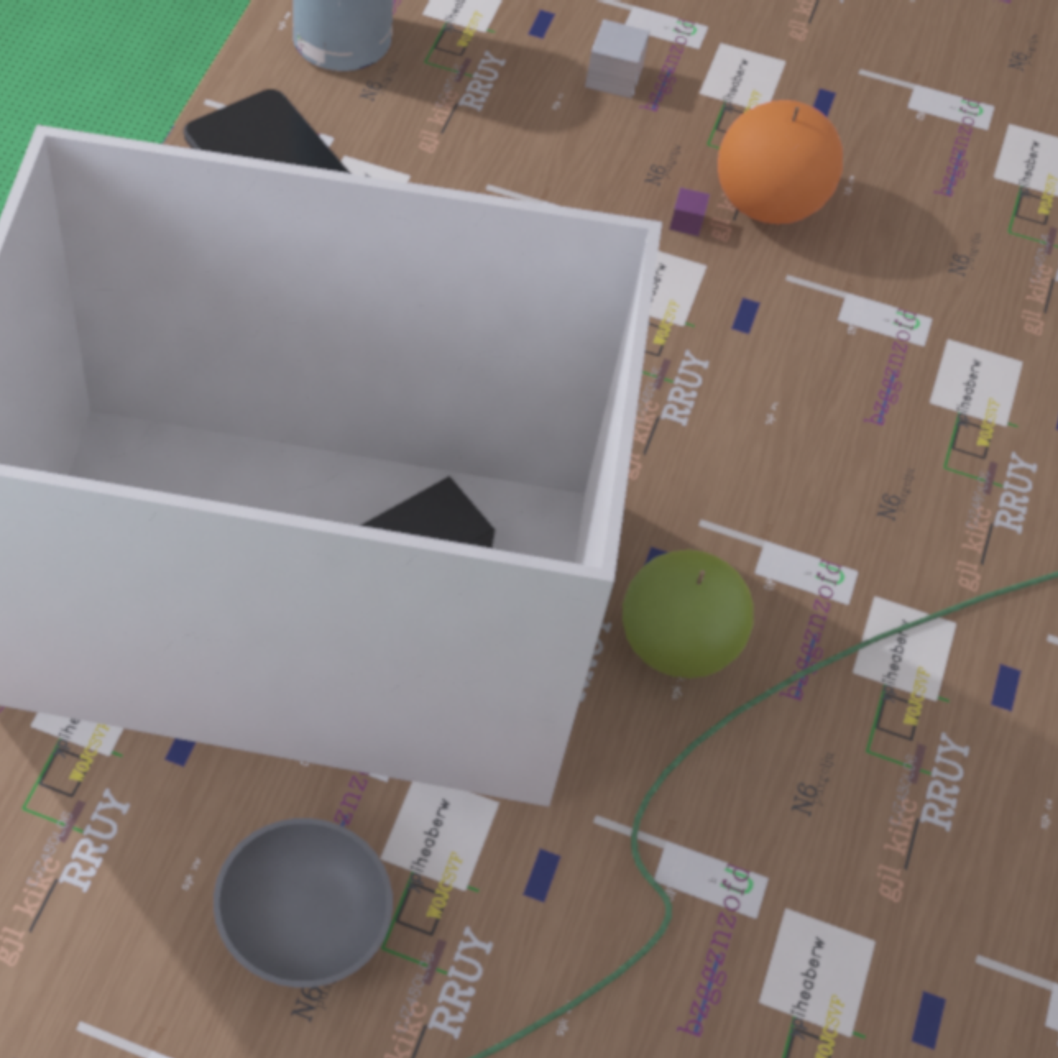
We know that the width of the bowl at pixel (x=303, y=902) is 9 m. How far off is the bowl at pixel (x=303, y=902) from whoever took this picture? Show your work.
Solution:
9 m can't be right, so I'll go by the picture.
Physical size ~ 8.6 cm
Endpoints: (214, 902), (391, 902)
Size in the image = 391 - 214 = 177 px
Focal length ~ 1790 px
Depth = focal length * physical size / size in the image = 1790 * 8.6 / 177 = 87.0 cm
